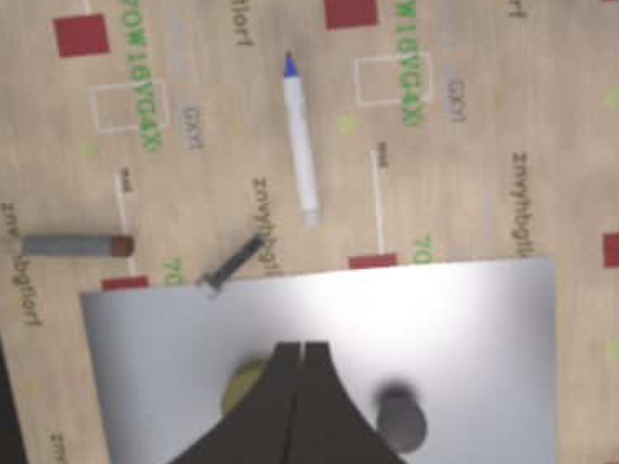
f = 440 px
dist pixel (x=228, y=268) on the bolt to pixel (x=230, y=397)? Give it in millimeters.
109 mm.
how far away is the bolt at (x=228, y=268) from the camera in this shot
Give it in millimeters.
361 mm.
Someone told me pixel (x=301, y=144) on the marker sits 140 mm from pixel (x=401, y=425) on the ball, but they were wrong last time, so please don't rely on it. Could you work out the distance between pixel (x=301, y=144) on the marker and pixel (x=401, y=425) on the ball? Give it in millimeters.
234 mm.
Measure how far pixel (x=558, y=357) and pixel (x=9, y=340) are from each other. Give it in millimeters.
478 mm.
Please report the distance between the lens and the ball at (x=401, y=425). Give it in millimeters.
349 mm.
